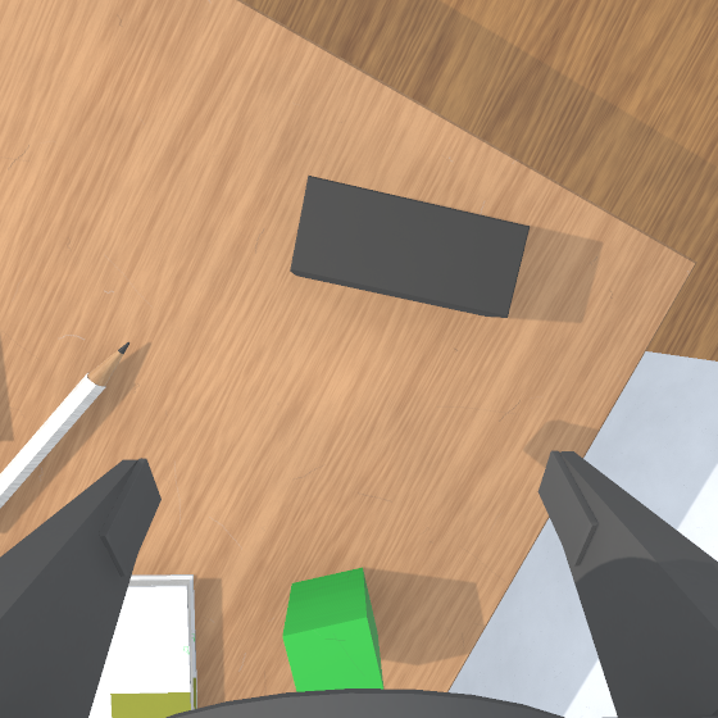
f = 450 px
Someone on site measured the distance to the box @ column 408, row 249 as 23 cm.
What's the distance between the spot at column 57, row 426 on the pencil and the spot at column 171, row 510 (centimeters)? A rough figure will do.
8
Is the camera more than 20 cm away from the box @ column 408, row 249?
Yes
